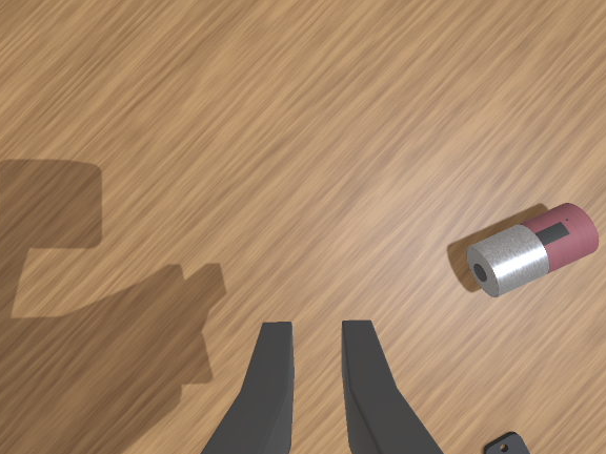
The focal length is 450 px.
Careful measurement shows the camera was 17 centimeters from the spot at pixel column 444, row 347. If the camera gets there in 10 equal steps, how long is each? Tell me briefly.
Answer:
That would be 1.7 centimeters.
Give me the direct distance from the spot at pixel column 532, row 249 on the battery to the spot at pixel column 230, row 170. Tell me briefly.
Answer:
I get 11 centimeters.
